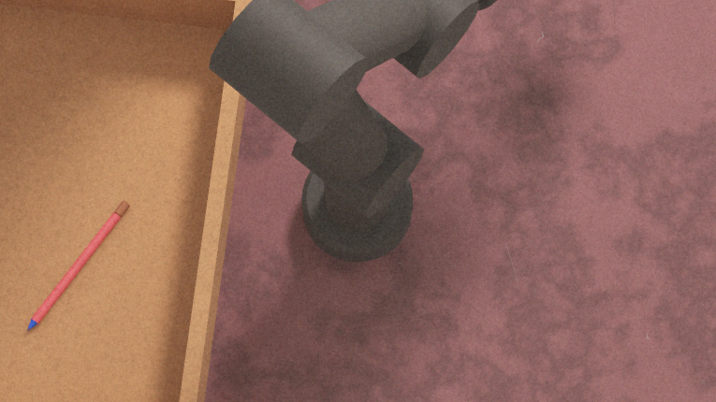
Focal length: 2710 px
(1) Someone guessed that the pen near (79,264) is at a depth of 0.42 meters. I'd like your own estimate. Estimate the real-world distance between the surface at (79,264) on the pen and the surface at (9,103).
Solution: 0.15 meters
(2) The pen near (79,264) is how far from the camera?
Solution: 2.22 meters
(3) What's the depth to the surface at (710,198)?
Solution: 2.24 meters
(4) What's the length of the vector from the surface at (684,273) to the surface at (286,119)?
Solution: 0.62 meters
